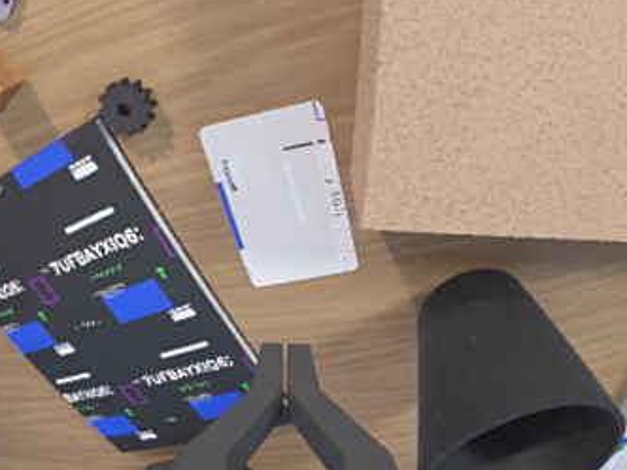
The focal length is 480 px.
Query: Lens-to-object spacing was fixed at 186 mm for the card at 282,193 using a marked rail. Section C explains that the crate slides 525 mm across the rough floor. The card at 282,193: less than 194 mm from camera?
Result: Yes.
